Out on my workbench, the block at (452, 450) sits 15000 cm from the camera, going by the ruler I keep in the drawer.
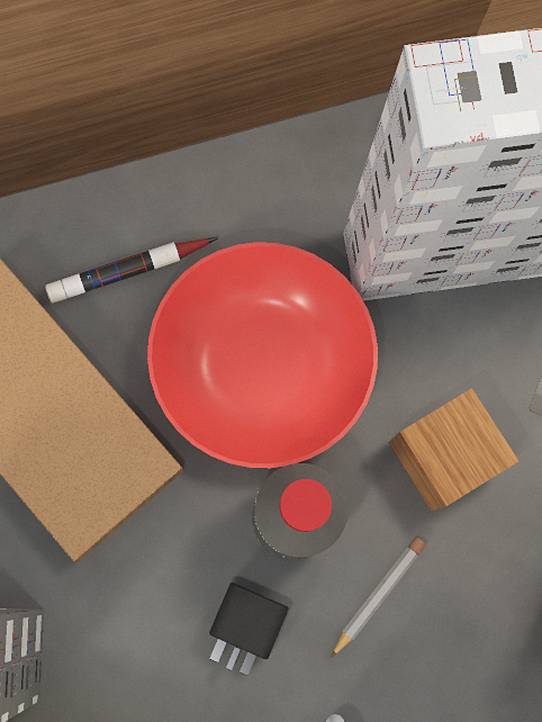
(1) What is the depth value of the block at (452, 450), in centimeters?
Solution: It looks closer to 76.5 cm, so I'd double-check that 15000 cm.
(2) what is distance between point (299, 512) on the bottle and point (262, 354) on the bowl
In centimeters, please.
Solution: 18.5 cm.
